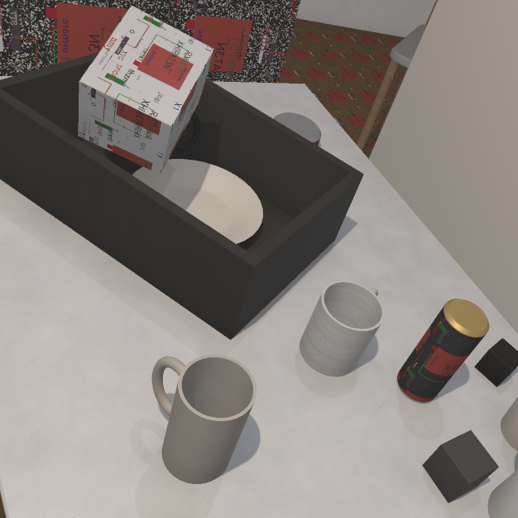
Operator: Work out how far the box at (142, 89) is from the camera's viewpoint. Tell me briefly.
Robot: About 62.5cm from the camera.
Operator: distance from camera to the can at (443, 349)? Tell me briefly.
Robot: Its depth is about 62.2cm.
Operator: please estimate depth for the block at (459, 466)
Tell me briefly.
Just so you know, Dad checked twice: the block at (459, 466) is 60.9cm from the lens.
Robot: That's 60.9cm.
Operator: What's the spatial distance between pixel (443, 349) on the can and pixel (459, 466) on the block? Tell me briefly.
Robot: 12.5cm
